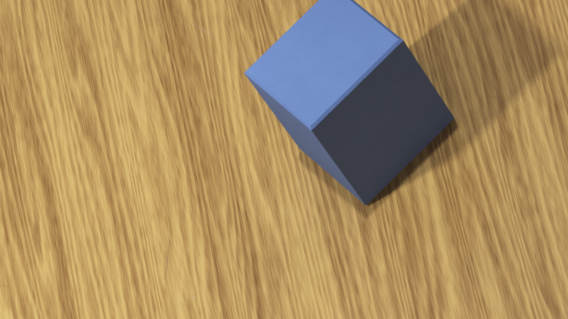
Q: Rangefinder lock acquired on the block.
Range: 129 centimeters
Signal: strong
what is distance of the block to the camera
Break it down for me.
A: Distance from the camera ~ 129.0 cm (as stated)
Answer: 129.0 cm
